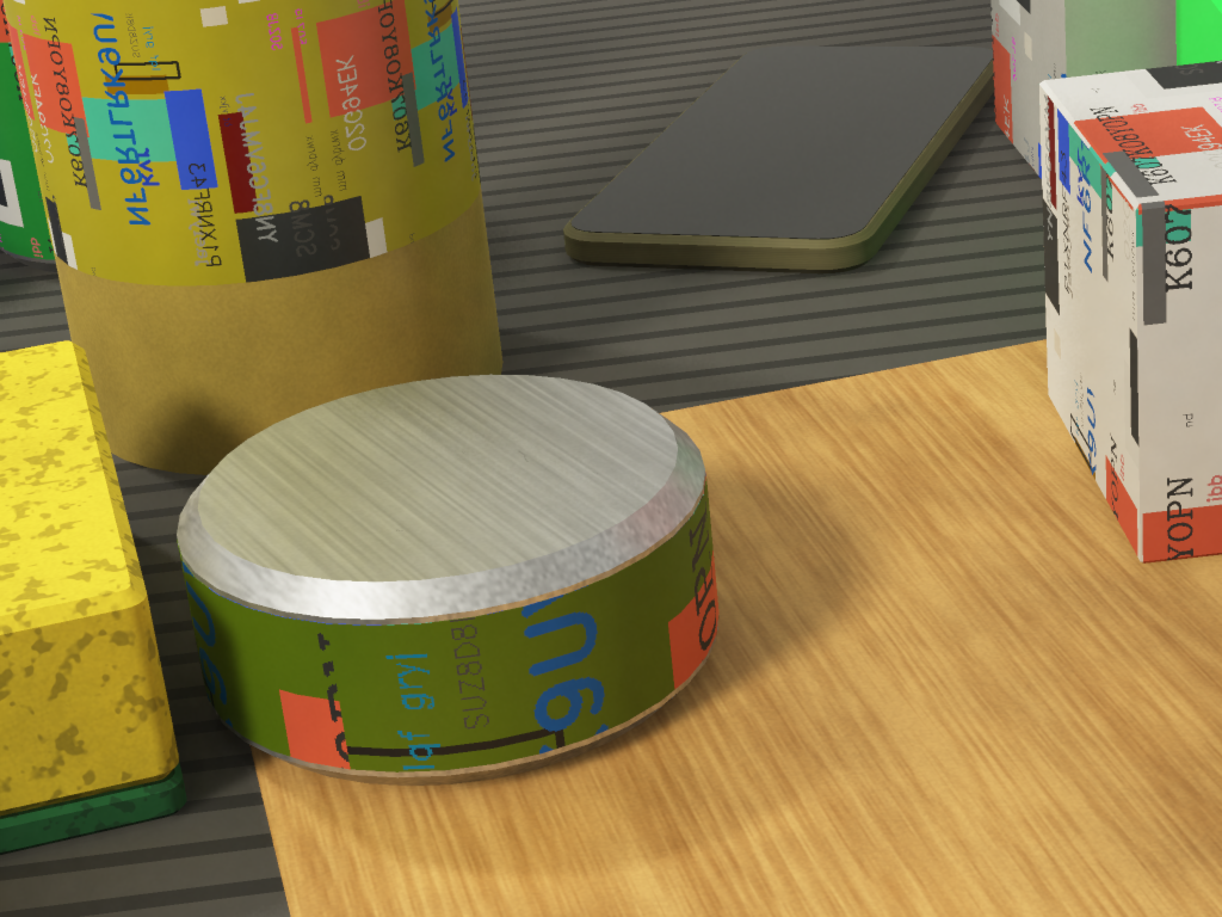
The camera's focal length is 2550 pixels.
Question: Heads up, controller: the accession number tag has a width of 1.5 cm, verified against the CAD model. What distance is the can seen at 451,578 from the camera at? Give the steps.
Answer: Physical span ≈ 8.2 cm
Edges: (190, 613), (713, 547)
Apparent span = sqrt((713 - 190)^2 + (613 - 547)^2) = 527 px
Distance from the camera = focal length * physical span / apparent span = 2550 * 8.2 / 527 = 39.7 cm
